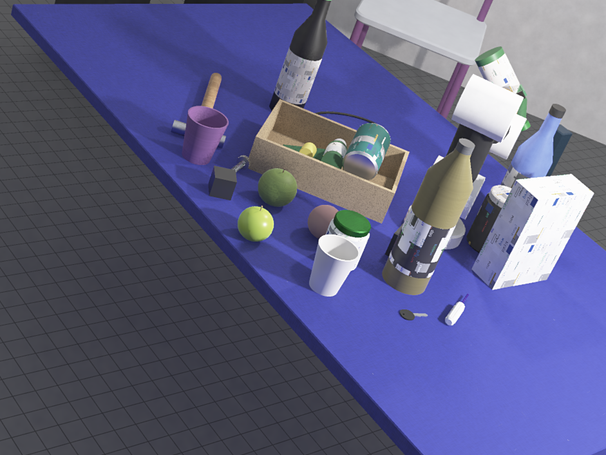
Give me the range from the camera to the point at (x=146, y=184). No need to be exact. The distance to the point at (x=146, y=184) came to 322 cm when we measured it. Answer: 322 cm, as you mentioned.
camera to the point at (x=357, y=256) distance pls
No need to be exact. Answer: That's 191 cm.
